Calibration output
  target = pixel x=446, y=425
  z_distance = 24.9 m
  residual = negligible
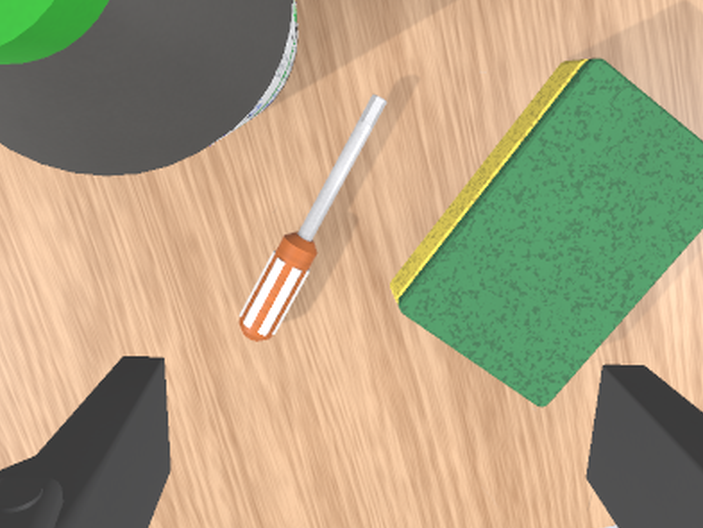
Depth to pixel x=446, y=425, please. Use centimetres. 24.9 m can't be right. It looks like about 24.9 centimetres.
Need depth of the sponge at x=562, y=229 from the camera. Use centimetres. About 20.1 centimetres.
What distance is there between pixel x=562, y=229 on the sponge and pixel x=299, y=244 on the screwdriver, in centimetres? They're about 8.9 centimetres apart.
